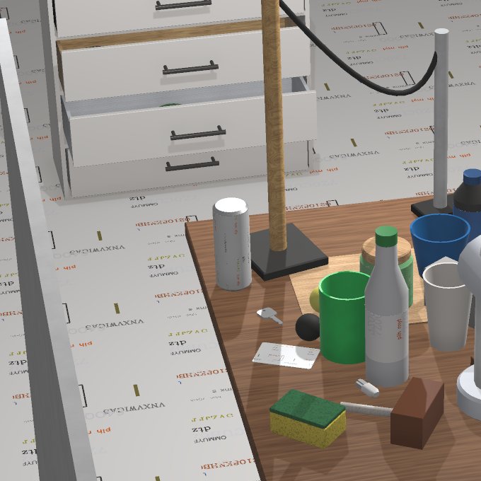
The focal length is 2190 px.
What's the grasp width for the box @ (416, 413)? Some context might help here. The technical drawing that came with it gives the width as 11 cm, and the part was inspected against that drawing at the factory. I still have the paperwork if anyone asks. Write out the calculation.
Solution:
Real size = 11.0 cm (given)
No estimate is needed, so the answer is 11.0 cm.
